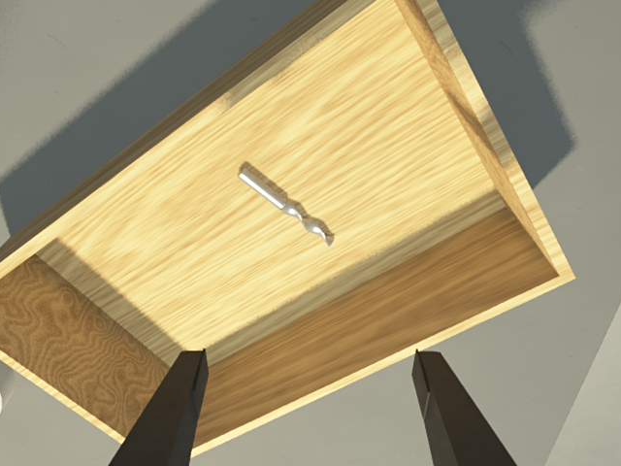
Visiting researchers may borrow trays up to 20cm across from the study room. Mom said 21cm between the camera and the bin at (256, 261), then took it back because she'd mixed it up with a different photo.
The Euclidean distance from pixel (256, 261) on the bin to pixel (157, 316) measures 7cm.
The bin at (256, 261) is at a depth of 26cm.
